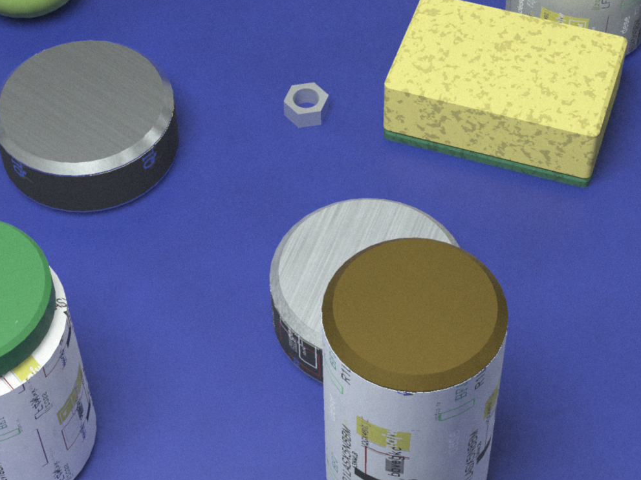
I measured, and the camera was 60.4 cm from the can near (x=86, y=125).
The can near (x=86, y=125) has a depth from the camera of 60.4 cm.
